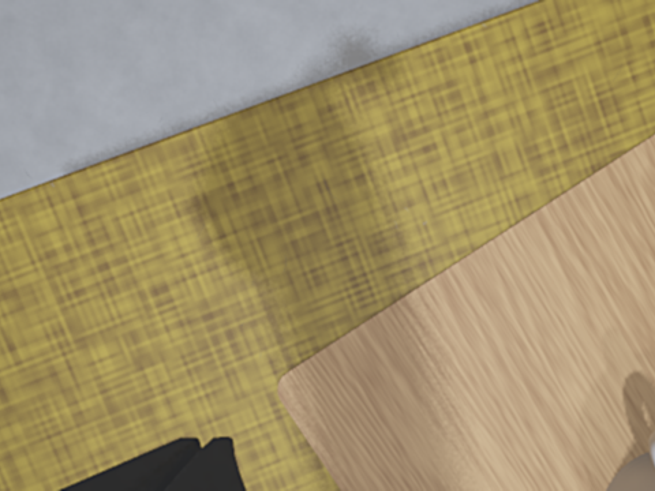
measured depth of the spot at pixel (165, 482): 9.2 cm
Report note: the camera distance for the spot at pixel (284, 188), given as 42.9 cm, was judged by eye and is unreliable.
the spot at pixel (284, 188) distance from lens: 27.6 cm
